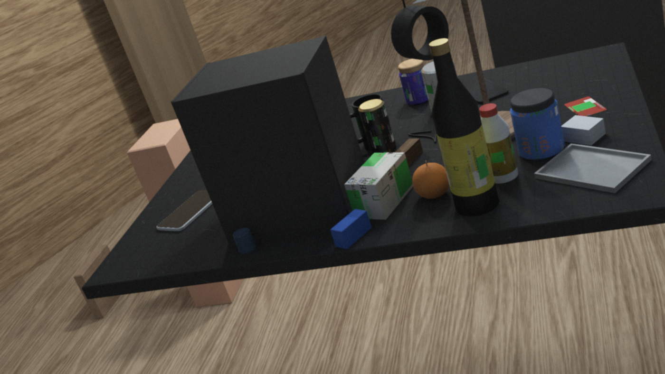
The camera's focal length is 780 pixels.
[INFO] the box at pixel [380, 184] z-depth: 1.38 metres
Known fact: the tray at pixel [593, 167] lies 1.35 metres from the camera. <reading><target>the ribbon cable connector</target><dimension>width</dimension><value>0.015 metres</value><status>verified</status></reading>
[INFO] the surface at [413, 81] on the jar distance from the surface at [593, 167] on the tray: 0.57 metres
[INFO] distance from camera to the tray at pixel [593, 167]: 1.35 metres
